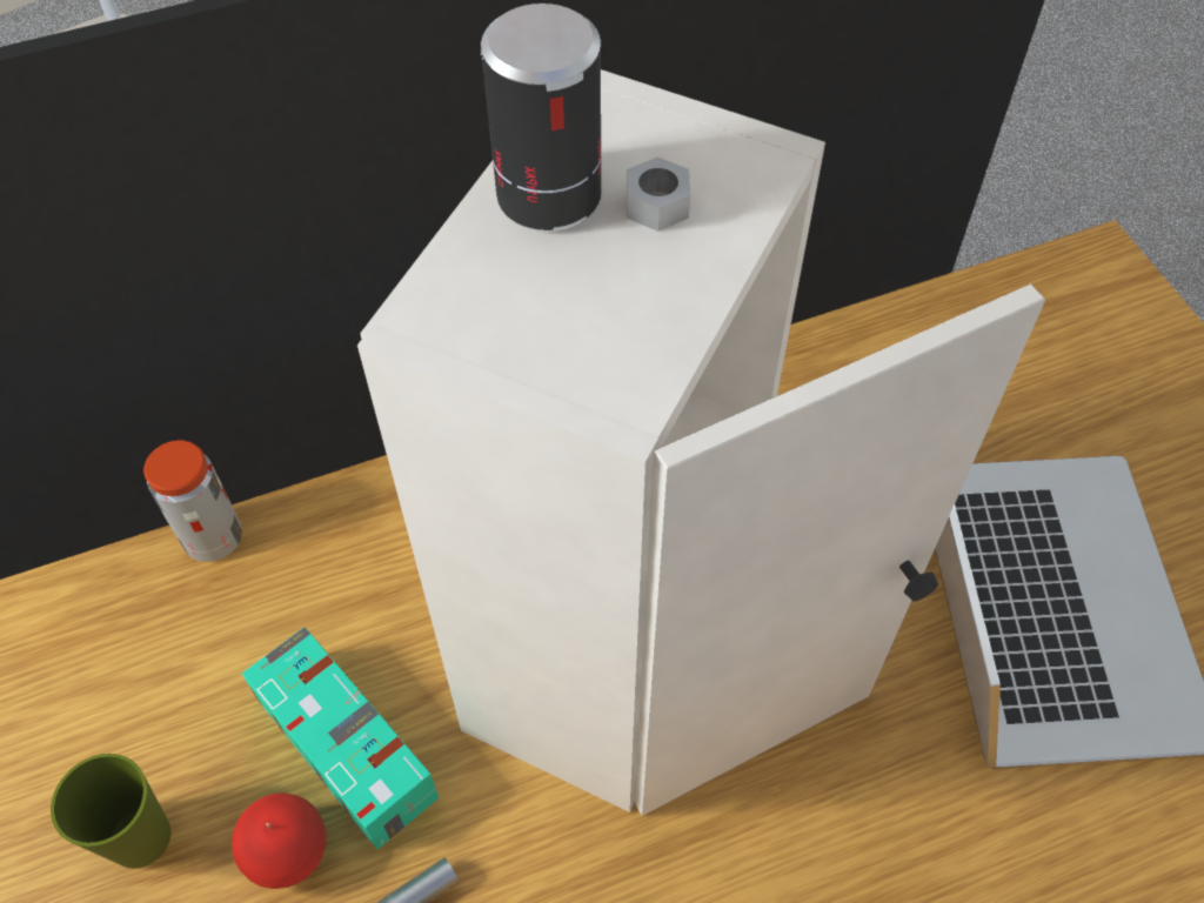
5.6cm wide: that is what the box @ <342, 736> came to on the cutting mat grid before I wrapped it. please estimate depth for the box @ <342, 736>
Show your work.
Real span = 5.6 cm (from the question)
Edges: (307, 763), (374, 709)
Span in the image = √((374 - 307)² + (763 - 709)²) = 86 px
Focal length ≈ 1250 px
Distance = focal length · real span / span in the image = 1250 · 5.6 / 86 = 81.4 cm
